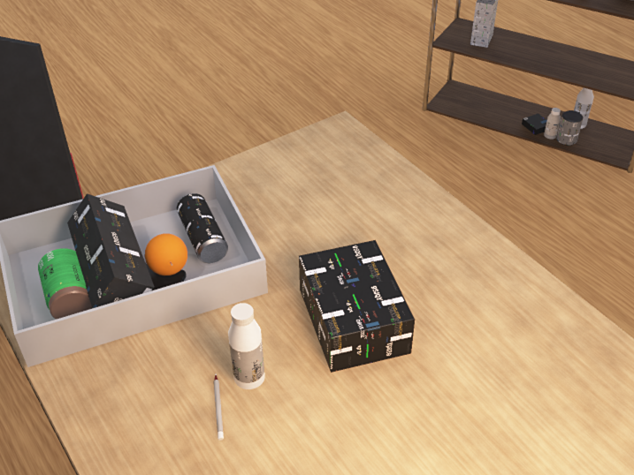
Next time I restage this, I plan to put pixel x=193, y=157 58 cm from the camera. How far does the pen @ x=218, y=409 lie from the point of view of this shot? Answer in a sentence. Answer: The depth is 112 cm.
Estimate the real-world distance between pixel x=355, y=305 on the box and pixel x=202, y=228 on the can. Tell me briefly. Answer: Approximately 31.6 cm.
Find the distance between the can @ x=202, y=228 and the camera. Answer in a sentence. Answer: The depth is 132.5 cm.
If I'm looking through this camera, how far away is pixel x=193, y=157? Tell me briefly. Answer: Close to 296.2 cm.
